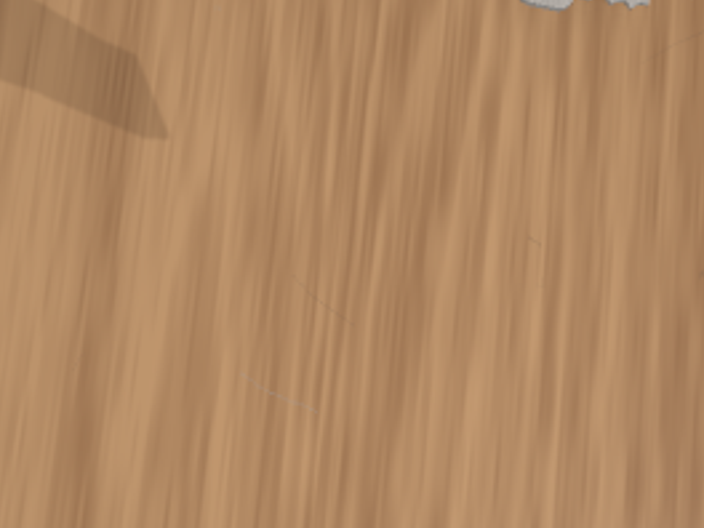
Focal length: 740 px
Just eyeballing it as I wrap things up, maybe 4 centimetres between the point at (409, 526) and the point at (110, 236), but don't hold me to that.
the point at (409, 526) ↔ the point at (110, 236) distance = 13 centimetres
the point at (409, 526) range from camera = 23 centimetres
